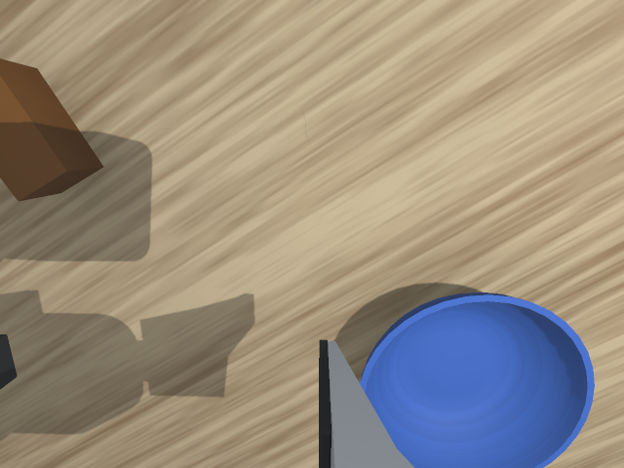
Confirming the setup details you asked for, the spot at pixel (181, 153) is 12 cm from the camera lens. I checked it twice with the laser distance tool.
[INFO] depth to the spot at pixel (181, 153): 12 cm
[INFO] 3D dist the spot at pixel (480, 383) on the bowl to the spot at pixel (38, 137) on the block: 17.7 cm
